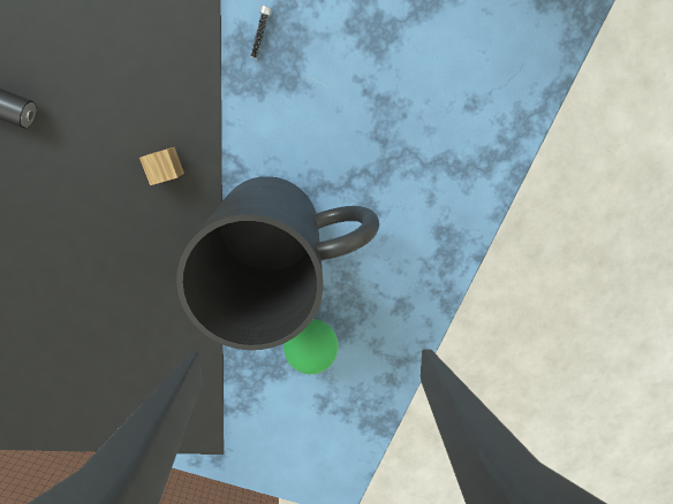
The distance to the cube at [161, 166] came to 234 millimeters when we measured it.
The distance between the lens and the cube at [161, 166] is 234 millimeters.
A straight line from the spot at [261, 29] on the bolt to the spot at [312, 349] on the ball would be 160 millimeters long.
